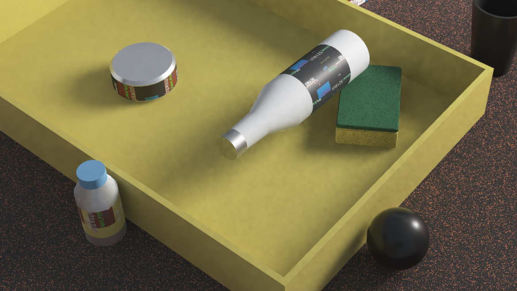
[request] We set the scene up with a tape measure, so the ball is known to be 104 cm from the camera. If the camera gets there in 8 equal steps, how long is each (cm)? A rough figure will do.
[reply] That would be 13 cm.
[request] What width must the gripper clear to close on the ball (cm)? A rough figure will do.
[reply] 8 cm wide.
